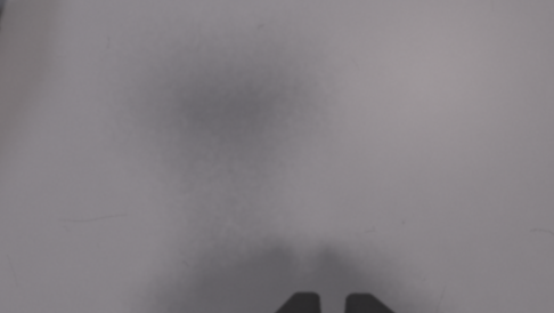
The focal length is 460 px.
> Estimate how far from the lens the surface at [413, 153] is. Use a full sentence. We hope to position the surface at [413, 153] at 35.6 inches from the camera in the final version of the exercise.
The distance between the lens and the surface at [413, 153] is 5.9 inches.
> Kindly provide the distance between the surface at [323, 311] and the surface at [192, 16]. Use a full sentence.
The Euclidean distance from the surface at [323, 311] to the surface at [192, 16] measures 4.3 inches.
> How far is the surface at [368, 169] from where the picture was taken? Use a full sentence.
The camera sees the surface at [368, 169] at a depth of 6 inches.
